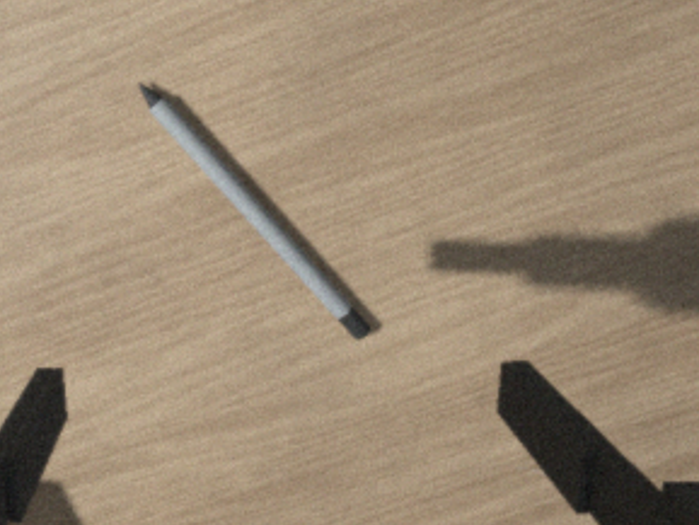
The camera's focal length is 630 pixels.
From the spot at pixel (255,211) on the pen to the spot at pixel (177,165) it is 3.1 cm.
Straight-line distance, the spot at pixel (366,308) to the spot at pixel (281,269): 3.4 cm.
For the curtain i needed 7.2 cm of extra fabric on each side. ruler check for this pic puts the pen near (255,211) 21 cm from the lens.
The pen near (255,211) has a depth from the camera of 21 cm.
